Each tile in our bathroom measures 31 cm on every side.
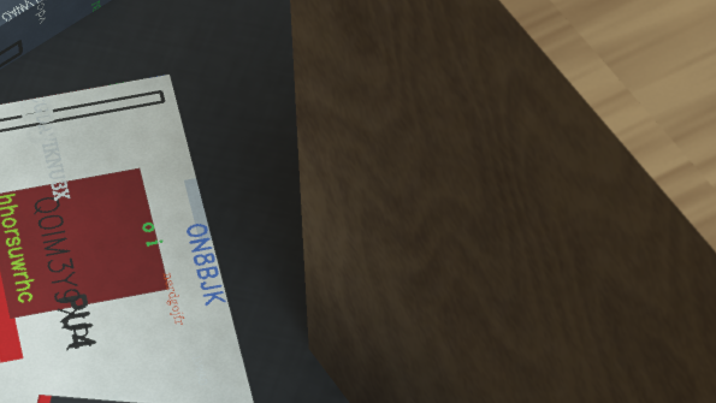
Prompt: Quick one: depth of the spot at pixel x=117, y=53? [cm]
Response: The depth is 138.8 cm.

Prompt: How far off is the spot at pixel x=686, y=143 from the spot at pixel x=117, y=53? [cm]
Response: Straight line: 42.2 cm.

